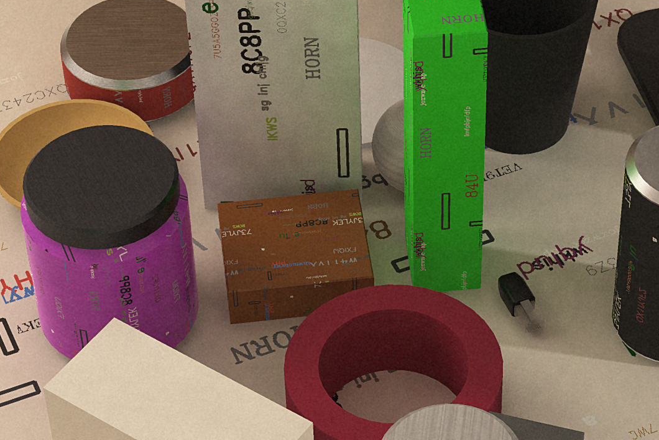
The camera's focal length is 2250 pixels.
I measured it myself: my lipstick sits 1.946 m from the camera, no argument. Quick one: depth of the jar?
Approx. 1.13 m
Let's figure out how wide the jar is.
Approx. 0.085 m
